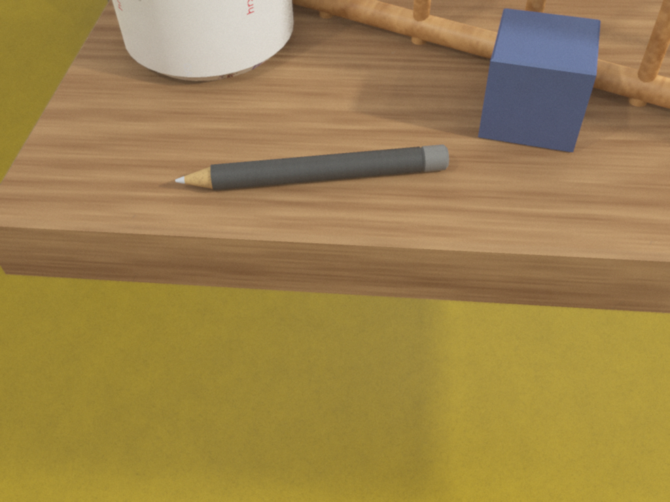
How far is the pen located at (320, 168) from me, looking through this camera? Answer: 23.3 cm
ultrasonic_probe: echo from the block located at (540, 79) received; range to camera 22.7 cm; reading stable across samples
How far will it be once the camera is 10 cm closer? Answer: 12.7 cm
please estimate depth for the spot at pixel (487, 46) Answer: 27.5 cm
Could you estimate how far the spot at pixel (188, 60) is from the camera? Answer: 26.6 cm
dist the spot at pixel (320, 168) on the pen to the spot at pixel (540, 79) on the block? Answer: 7.7 cm
